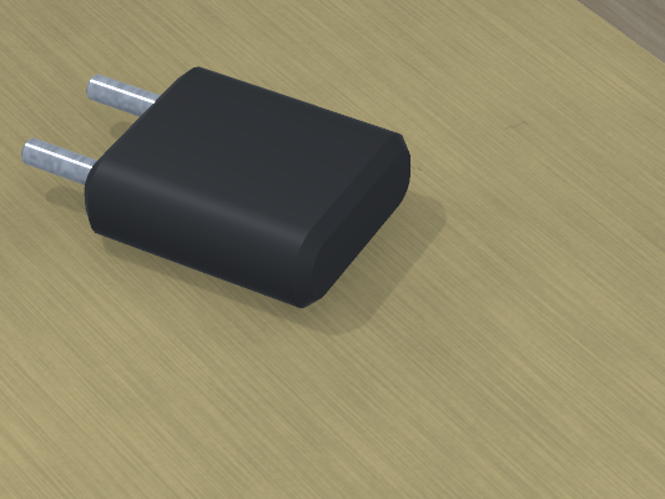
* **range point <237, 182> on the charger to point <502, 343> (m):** 0.048
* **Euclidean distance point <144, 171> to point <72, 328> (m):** 0.027
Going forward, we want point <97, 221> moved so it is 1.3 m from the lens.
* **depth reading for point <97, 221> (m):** 0.427
